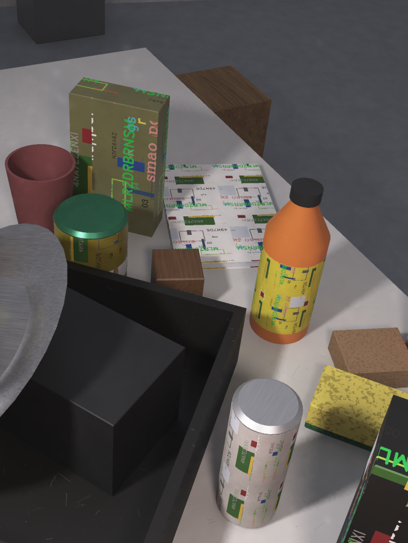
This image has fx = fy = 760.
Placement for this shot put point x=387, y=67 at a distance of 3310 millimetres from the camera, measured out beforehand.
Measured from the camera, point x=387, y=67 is 3310 millimetres away.
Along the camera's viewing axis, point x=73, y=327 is 729 millimetres out.
